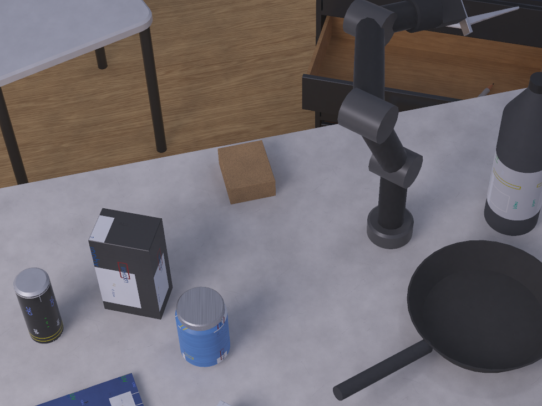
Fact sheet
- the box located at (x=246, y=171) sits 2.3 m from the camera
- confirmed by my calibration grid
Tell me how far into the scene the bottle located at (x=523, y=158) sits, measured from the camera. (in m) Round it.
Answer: It's 2.1 m away.
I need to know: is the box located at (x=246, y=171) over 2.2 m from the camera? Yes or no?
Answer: Yes.
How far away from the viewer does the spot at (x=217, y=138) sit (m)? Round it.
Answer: The depth is 3.7 m.
